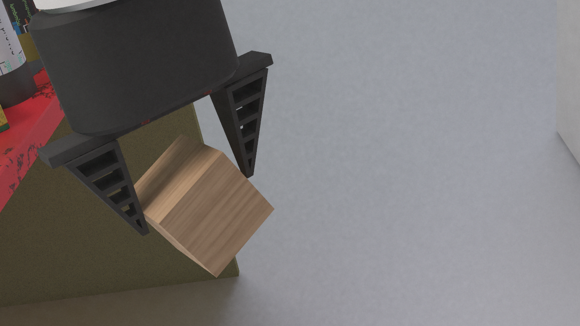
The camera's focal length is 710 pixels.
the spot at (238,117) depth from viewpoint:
37cm.
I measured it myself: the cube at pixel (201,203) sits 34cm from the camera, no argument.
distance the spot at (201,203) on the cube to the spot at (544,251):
138.8cm.
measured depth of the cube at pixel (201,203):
34cm.
